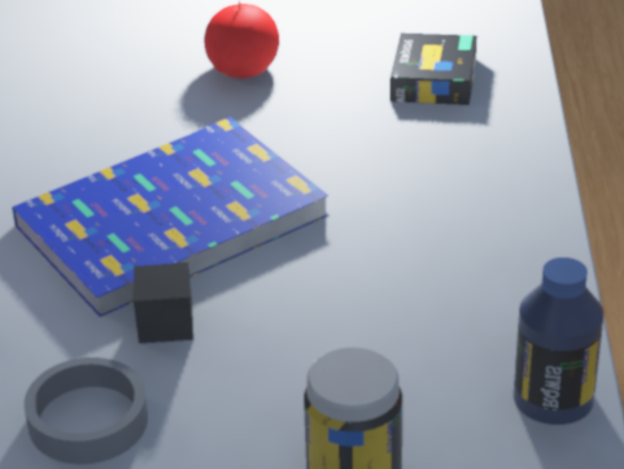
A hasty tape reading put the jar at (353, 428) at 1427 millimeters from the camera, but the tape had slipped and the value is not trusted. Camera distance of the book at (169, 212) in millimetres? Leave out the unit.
1362
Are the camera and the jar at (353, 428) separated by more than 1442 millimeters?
nope
